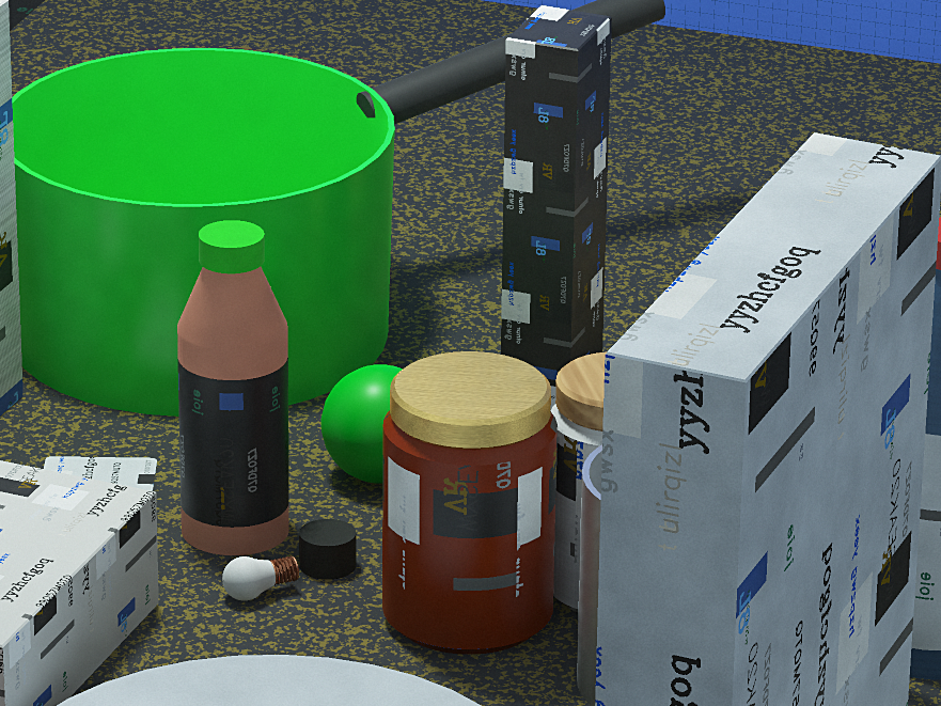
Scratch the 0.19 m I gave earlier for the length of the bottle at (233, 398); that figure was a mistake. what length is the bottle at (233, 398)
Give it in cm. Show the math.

Distance from the camera ≈ 212.4 cm
Endpoints: (231, 220), (234, 554)
Size in pixels = √((234 − 231)² + (554 − 220)²) = 334 px
Focal length ≈ 4600 px
Physical size = distance from the camera × size in pixels / focal length = 212.4 × 334 / 4600 = 15.4 cm
